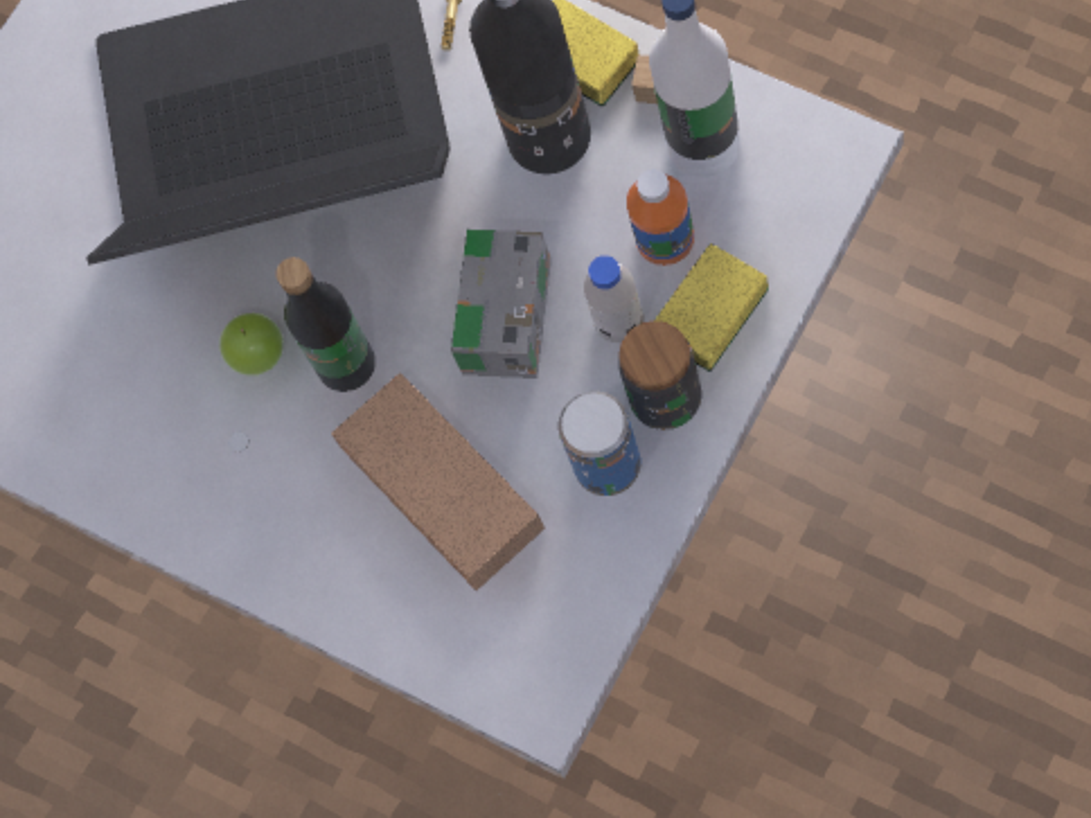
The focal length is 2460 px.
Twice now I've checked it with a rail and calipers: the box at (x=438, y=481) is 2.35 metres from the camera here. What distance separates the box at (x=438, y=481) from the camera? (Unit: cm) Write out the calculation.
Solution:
Depth ~ 235.0 cm (given)
No estimate is needed, so the answer is 235.0 cm.
